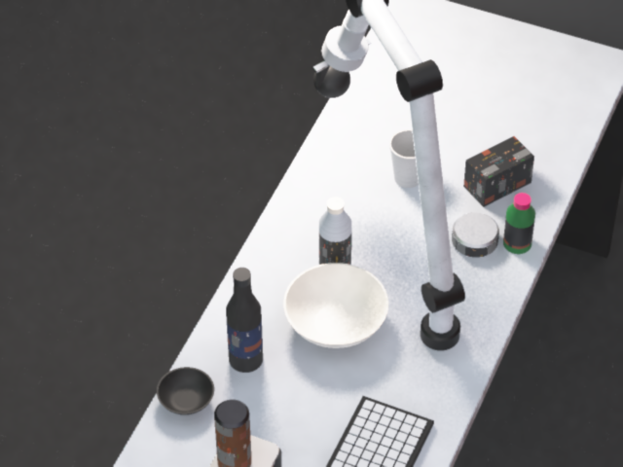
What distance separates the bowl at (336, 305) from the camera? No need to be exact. 3.5 metres
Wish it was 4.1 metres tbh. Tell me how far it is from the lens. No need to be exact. 3.5 metres
